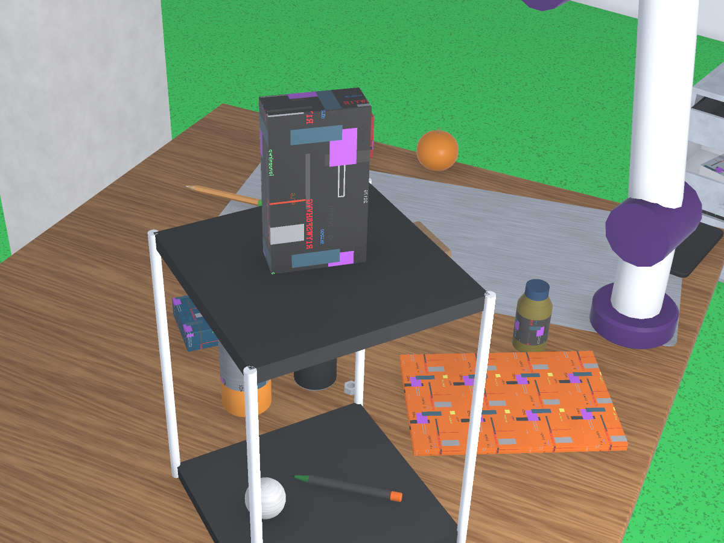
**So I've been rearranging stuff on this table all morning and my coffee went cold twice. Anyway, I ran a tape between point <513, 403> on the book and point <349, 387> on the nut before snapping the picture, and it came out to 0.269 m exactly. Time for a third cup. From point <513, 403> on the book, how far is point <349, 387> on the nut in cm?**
26.9

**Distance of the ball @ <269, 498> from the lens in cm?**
146.6

